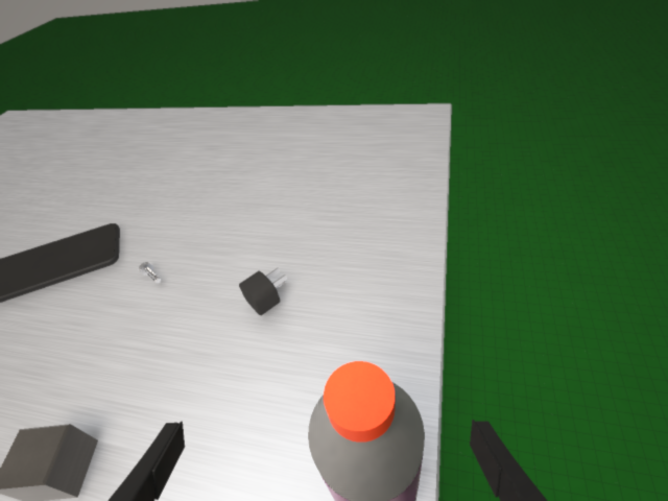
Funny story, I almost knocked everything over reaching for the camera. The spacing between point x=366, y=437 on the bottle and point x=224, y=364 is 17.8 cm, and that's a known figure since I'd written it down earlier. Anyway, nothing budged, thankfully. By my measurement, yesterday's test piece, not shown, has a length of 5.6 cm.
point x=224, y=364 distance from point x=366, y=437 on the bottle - 17.8 cm
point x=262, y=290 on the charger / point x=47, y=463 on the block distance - 16 cm
